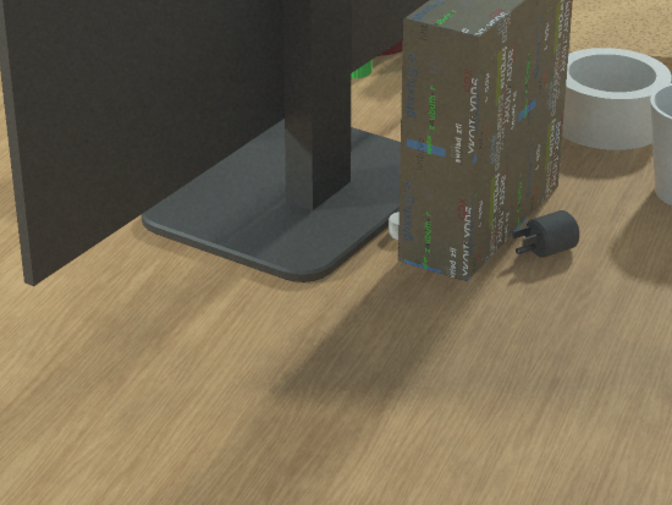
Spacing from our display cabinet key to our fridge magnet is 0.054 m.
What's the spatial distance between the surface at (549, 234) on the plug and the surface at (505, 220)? 0.04 m
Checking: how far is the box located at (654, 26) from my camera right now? 1.57 m
